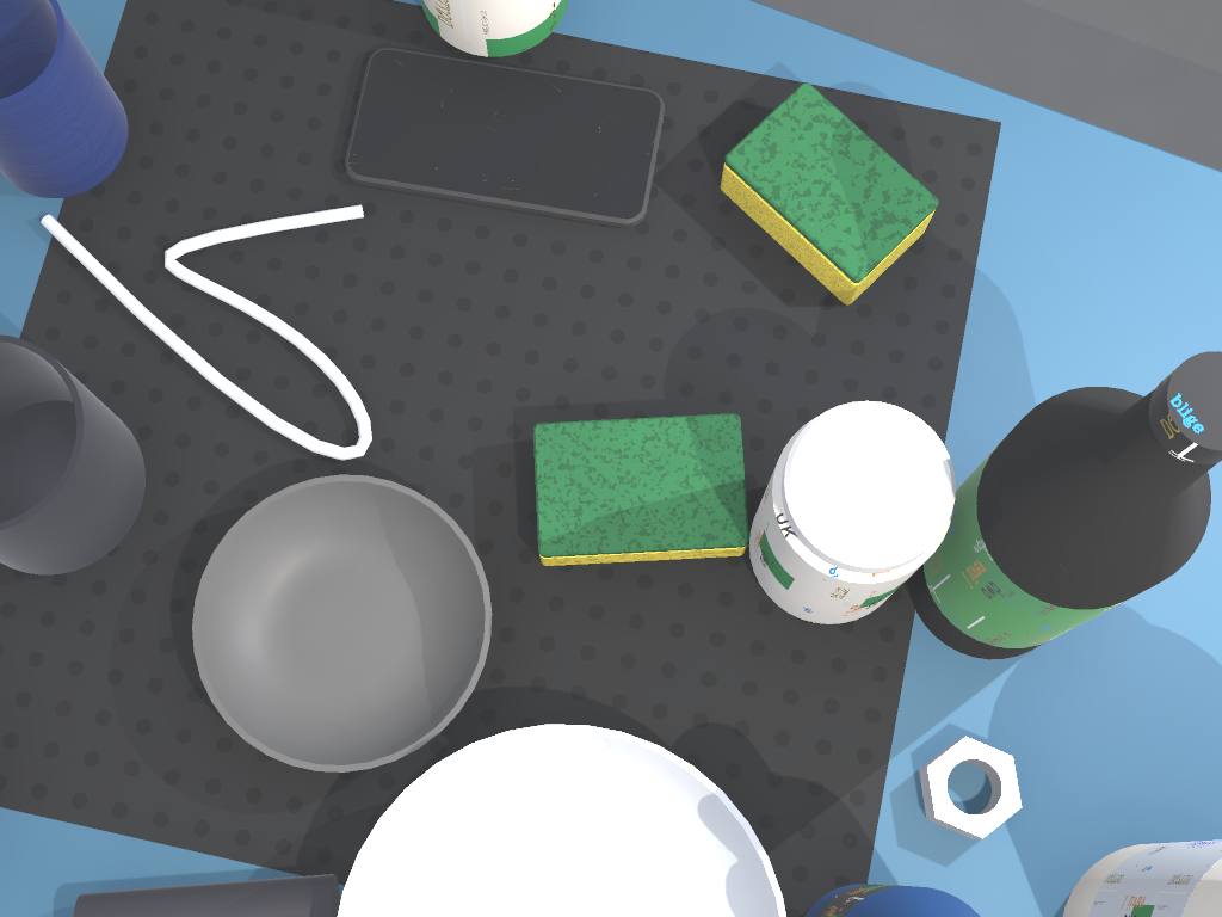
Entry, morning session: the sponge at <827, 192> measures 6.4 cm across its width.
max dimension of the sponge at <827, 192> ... 9.1 cm.
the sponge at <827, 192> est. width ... 6.4 cm.
